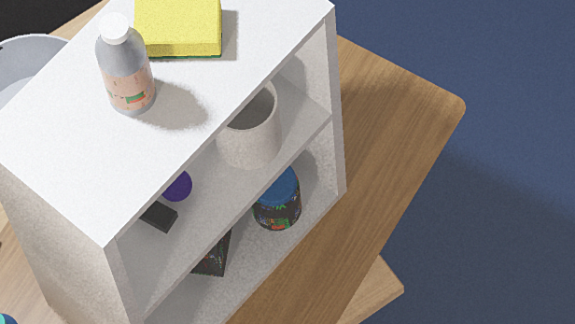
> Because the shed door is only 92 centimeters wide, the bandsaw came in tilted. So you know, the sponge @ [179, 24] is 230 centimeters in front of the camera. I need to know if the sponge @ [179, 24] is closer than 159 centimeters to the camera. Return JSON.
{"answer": false}
